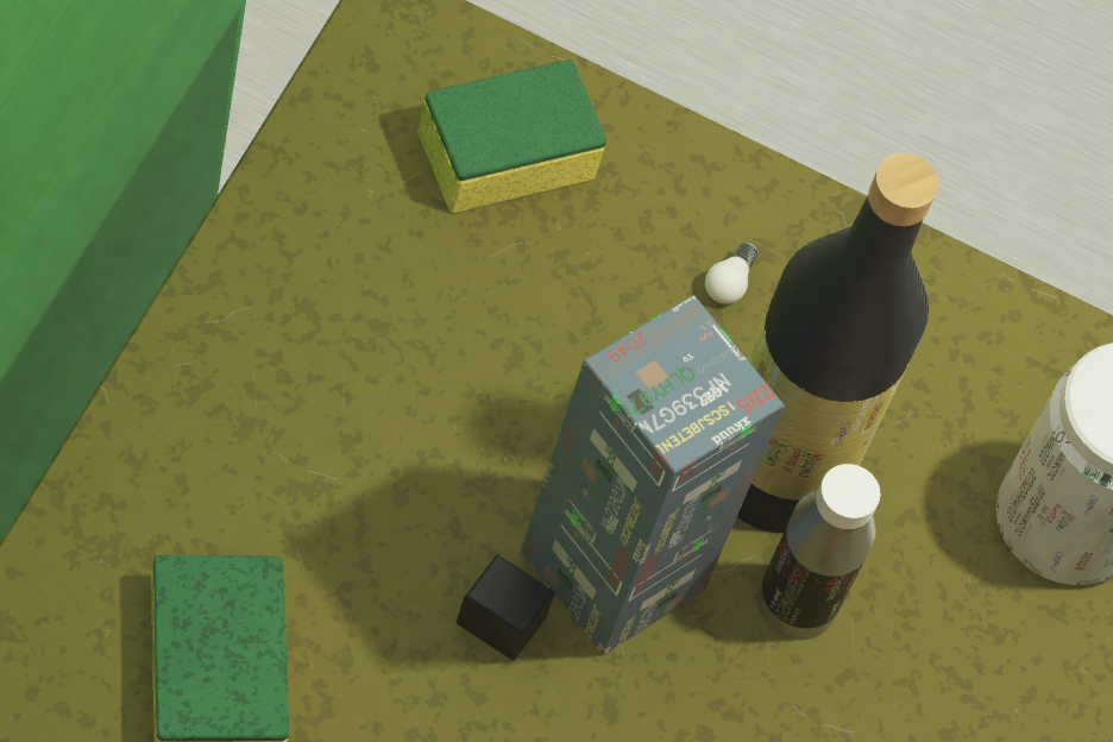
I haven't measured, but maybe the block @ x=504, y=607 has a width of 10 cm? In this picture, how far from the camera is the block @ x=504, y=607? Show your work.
Actual size ≈ 3.9 cm
Edges: (474, 586), (537, 628)
Size in the image = √((537 − 474)² + (628 − 586)²) = 76 px
Focal length ≈ 3870 px
Depth = focal length × actual size ÷ size in the image = 3870 × 3.9 ÷ 76 = 198.6 cm
